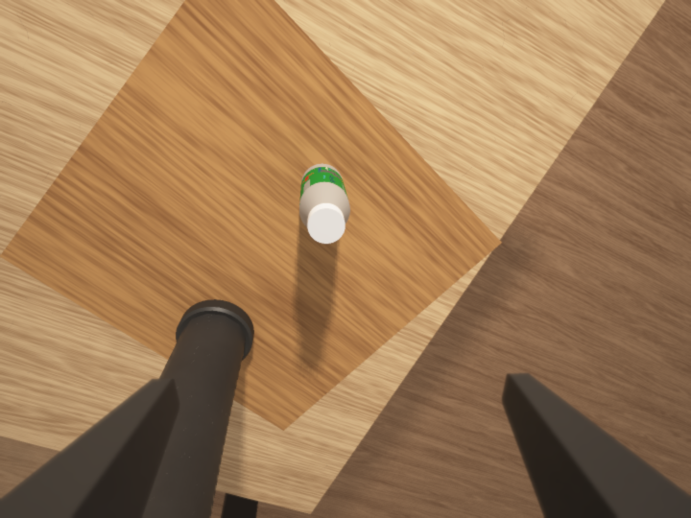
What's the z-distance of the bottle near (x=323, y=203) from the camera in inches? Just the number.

13.3

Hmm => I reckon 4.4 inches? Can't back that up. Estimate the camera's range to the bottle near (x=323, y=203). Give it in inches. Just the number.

13.3

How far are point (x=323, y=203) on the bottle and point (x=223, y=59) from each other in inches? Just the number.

7.1

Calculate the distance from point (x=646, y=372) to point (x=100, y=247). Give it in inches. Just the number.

84.1

